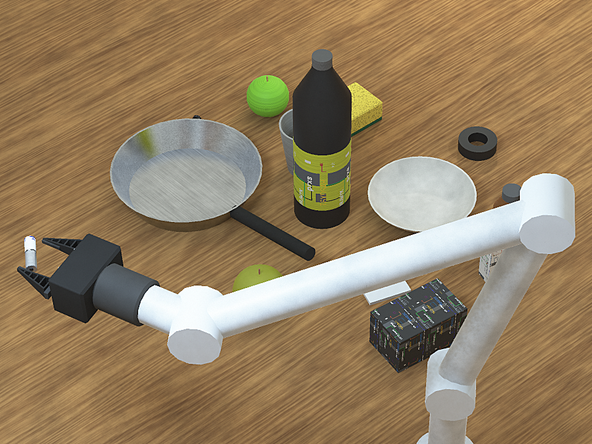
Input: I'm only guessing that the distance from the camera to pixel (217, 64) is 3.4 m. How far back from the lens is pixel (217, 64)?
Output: 3.03 m
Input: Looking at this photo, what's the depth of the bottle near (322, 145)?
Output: 2.62 m
